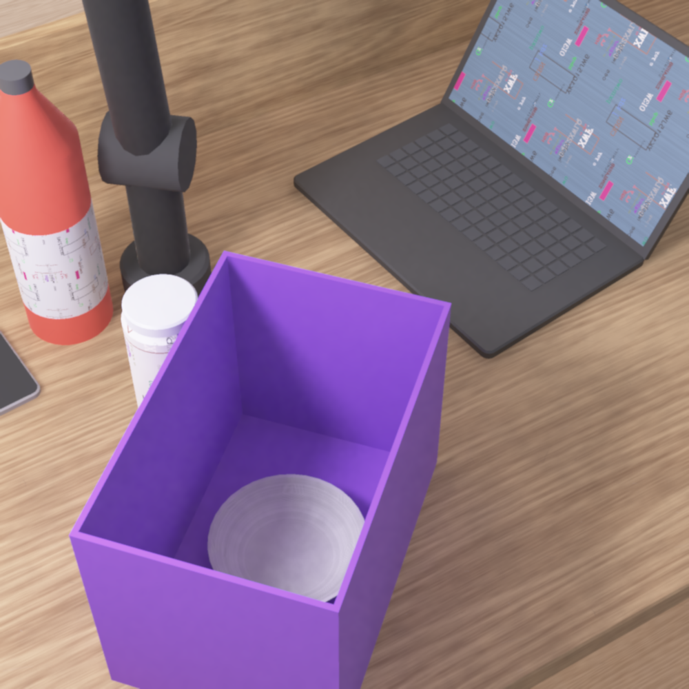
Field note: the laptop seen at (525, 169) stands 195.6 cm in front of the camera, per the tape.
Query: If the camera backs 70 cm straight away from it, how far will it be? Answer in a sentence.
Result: It works out to 265.6 cm.
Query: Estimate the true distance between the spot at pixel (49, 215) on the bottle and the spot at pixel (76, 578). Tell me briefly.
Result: 43.8 cm
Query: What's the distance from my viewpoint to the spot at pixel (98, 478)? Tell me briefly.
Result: 159.7 cm.
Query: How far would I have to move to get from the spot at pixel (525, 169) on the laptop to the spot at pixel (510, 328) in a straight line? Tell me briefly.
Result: 33.1 cm
